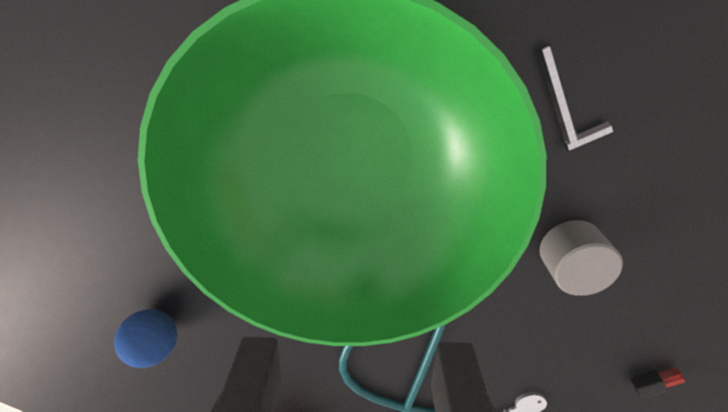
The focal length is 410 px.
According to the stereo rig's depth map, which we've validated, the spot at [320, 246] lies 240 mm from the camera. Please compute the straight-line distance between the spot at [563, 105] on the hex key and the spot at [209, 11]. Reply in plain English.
I get 176 mm.
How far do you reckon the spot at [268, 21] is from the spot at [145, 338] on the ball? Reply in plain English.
I get 205 mm.
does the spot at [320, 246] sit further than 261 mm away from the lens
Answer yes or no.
No.
